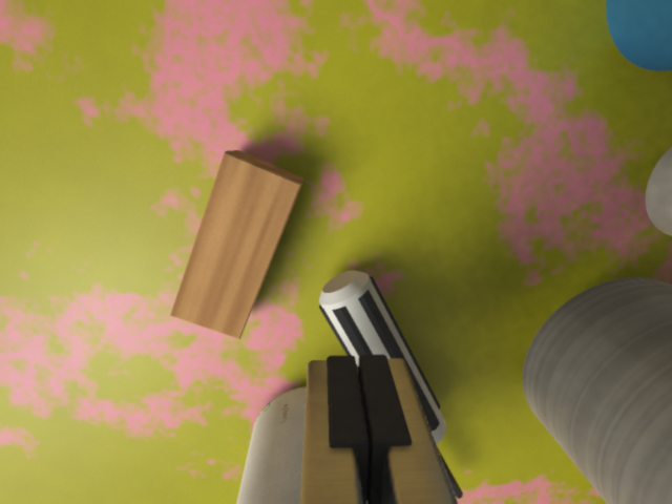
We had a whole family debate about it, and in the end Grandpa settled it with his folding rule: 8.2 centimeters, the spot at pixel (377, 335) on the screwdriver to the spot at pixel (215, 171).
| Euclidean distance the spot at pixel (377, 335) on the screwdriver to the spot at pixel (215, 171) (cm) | 8.2 |
